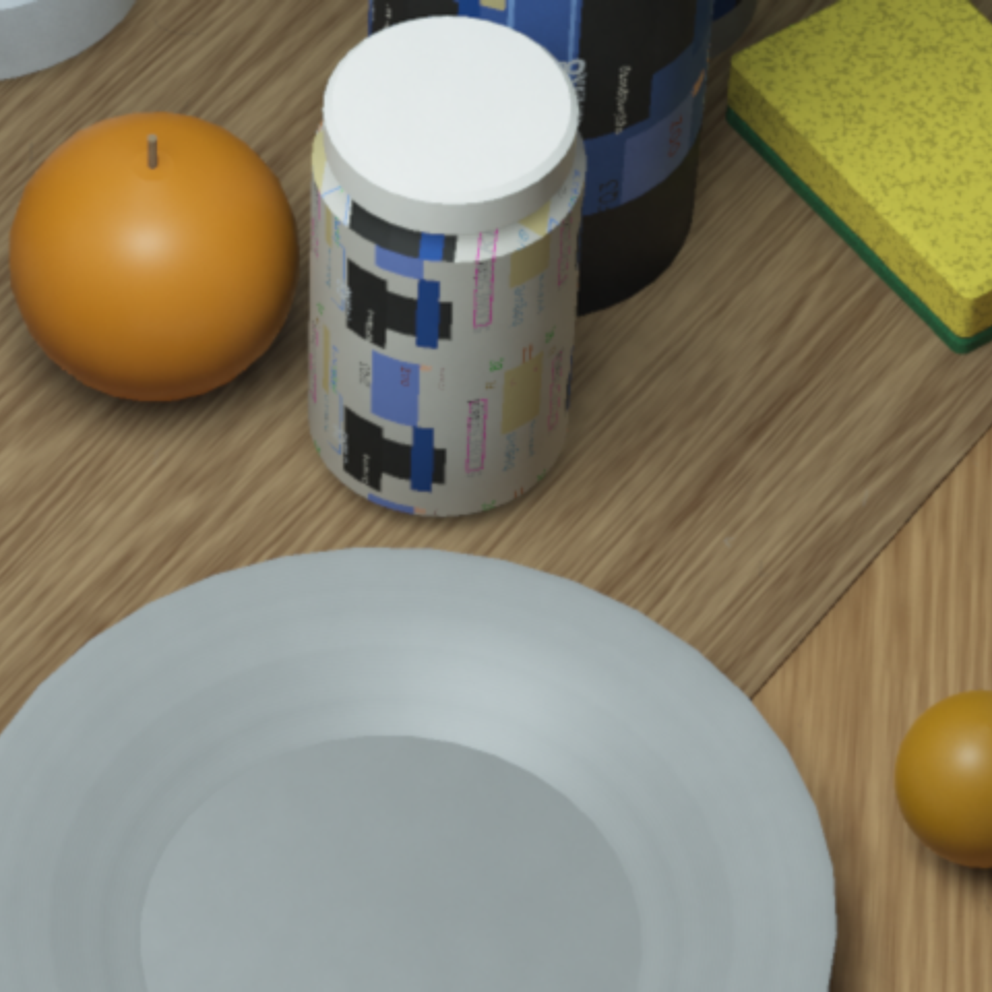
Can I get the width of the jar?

0.07 metres.

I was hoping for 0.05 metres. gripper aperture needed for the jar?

0.07 metres.

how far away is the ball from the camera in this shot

1.36 metres.

